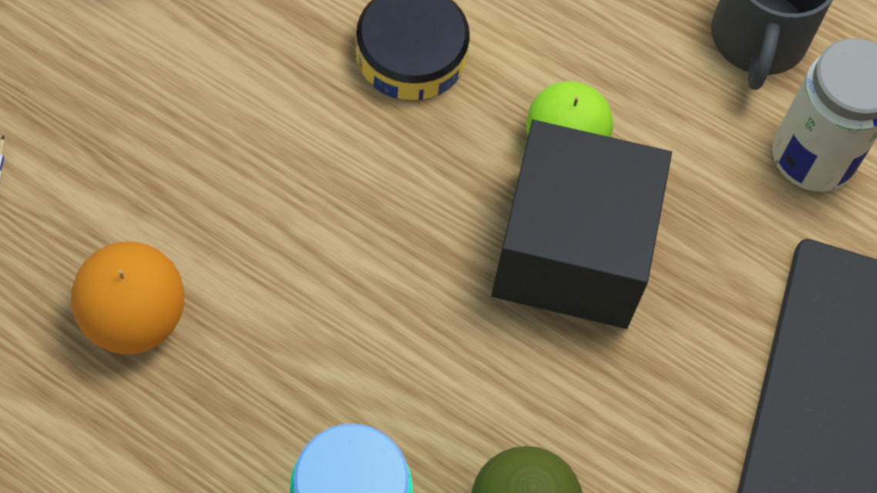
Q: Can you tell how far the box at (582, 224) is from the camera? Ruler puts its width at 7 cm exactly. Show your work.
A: Real size = 7.0 cm (as stated)
Edges: (512, 208), (655, 241)
Size in pixels = sqrt((655 - 512)^2 + (241 - 208)^2) = 147 px
Focal length ≈ 1660 px
Depth = focal length * real size / size in pixels = 1660 * 7.0 / 147 = 79.0 cm
